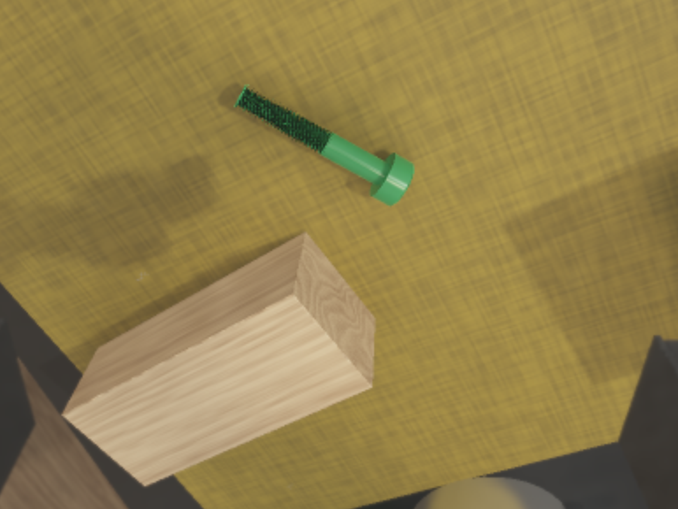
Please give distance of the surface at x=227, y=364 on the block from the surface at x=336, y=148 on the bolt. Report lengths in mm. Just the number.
77
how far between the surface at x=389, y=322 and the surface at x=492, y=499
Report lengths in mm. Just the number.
94
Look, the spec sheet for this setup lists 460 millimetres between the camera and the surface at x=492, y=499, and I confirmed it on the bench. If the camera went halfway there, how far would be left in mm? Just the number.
230
